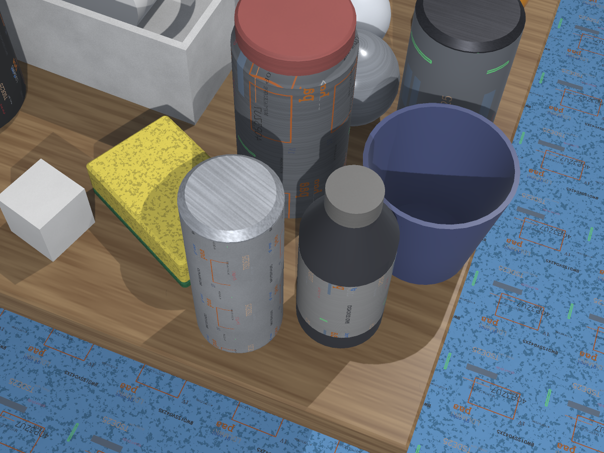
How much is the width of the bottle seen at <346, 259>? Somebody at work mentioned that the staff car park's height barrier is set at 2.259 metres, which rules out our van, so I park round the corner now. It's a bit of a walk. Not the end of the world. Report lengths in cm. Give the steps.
Distance from the camera ≈ 47.1 cm
Edge pixels: (297, 254), (394, 259)
Apparent span = √((394 - 297)² + (259 - 254)²) = 97 px
Focal length ≈ 880 px
True span = distance from the camera · apparent span / focal length = 47.1 · 97 / 880 = 5.2 cm
